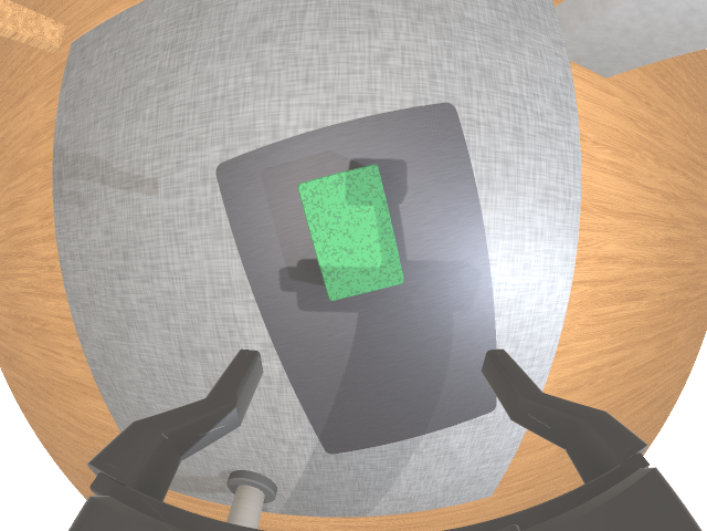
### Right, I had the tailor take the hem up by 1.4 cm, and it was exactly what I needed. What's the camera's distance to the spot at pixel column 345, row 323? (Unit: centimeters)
about 30 cm

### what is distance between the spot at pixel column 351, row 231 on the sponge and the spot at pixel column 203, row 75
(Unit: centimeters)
about 24 cm

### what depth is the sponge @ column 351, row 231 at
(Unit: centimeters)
about 24 cm

